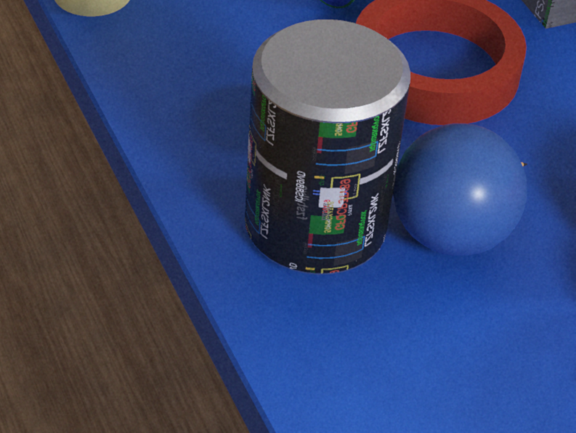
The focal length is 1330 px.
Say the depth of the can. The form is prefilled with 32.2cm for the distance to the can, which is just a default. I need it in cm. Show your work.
Real size ≈ 7.2 cm
Edges: (249, 143), (399, 150)
Size in pixels = √((399 - 249)² + (150 - 143)²) = 150 px
Depth = focal length × real size / size in pixels = 1330 × 7.2 / 150 = 63.8 cm
